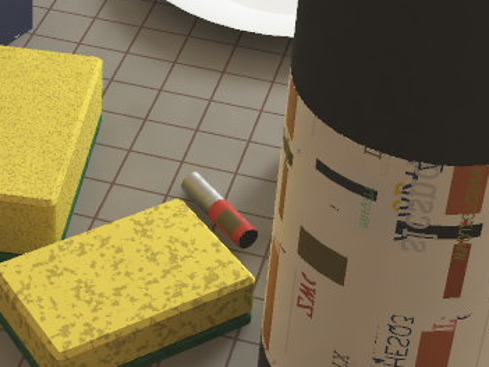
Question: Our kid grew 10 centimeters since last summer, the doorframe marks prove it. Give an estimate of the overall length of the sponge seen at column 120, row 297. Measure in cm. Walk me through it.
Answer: Depth ≈ 57.5 cm
Edges: (13, 340), (229, 249)
Size in the image = √((229 − 13)² + (340 − 249)²) = 234 px
Focal length ≈ 1470 px
Physical size = depth × size in the image / focal length = 57.5 × 234 / 1470 = 9.2 cm
